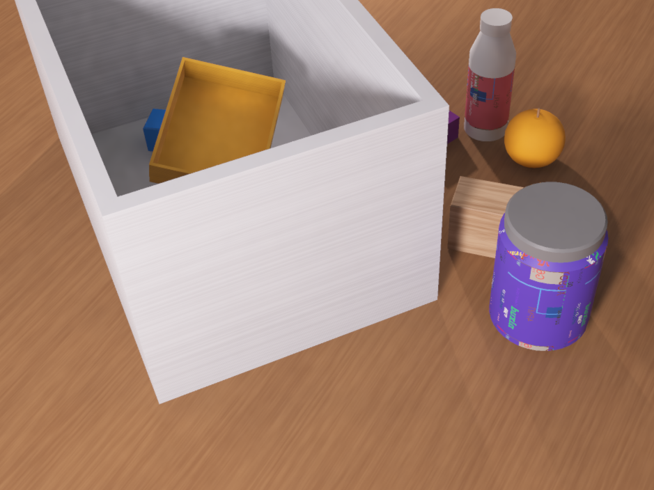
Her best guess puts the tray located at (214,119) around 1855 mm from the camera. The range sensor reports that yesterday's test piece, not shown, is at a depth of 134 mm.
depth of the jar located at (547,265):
733 mm.
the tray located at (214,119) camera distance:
882 mm.
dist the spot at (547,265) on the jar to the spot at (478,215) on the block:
132 mm.
